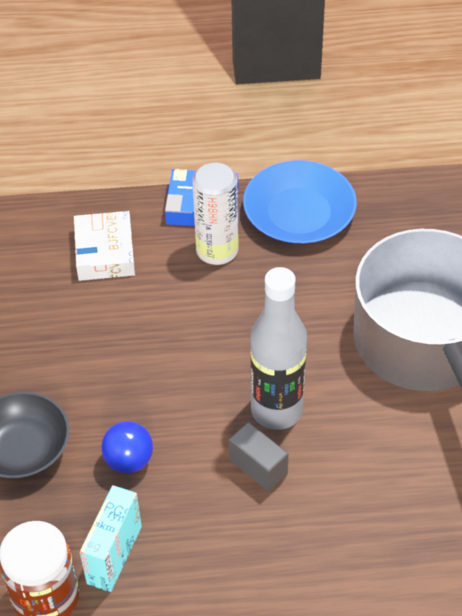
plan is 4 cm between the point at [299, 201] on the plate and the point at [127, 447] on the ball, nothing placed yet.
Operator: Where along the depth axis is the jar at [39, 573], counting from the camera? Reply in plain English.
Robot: The camera is 123 cm from the jar at [39, 573].
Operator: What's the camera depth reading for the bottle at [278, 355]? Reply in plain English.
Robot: I'd estimate 135 cm.
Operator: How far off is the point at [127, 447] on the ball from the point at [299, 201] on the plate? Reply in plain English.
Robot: They're about 46 cm apart.
